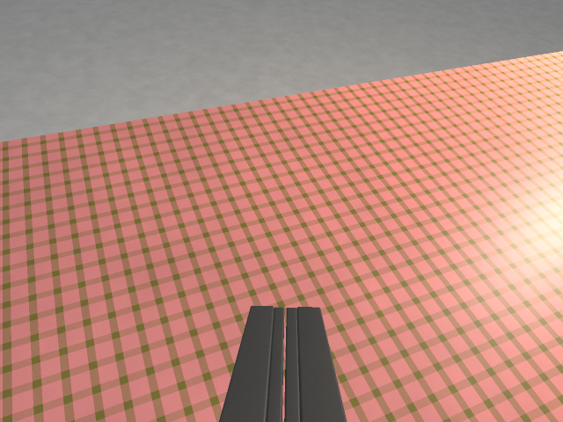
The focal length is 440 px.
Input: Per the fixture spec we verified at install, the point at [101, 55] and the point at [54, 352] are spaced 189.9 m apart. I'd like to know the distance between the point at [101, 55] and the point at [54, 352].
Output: Roughly 189.9 centimetres. The 189.9 m figure must have the wrong number or unit.
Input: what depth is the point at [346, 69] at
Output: 193.6 centimetres
